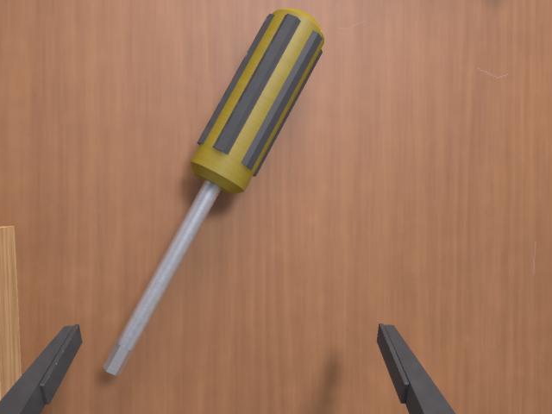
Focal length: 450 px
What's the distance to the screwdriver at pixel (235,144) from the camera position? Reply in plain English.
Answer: Seen from the camera, the screwdriver at pixel (235,144) lies at a depth of 148 mm.
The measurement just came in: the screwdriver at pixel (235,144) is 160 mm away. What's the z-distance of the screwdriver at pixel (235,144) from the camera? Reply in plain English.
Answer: The distance between the lens and the screwdriver at pixel (235,144) is 160 mm.
